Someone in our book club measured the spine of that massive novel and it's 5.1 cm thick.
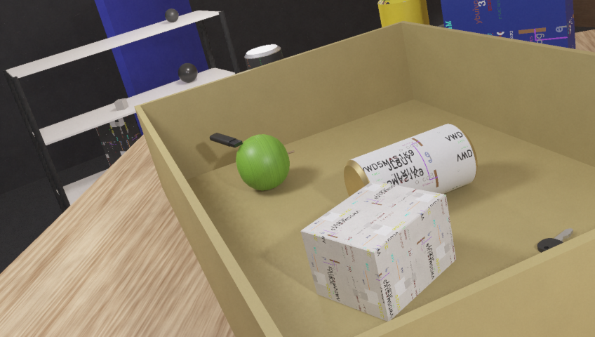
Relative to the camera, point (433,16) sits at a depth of 514.7 cm.
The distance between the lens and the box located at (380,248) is 46.7 cm.
